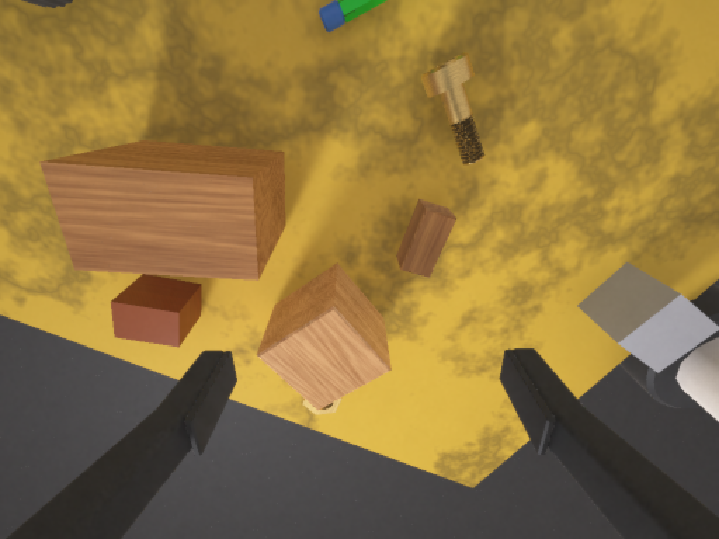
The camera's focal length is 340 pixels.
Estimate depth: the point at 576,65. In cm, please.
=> 17.2
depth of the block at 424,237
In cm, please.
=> 18.9
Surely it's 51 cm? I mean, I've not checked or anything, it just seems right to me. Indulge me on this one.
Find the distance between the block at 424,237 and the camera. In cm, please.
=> 18.9
